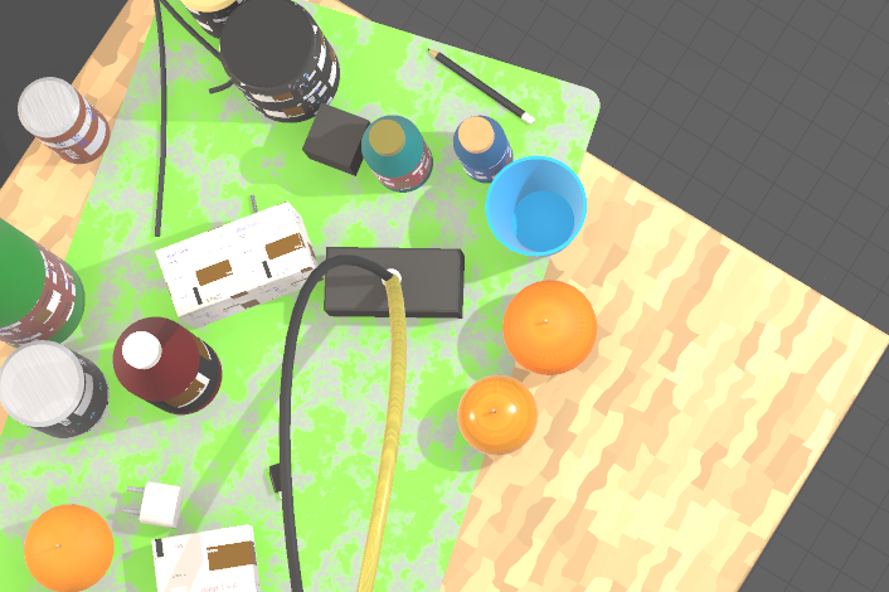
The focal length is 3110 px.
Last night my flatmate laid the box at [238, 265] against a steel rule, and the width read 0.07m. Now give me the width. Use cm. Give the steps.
Physical size ~ 7.0 cm, as given
No estimate is needed, so the answer is 7.0 cm.
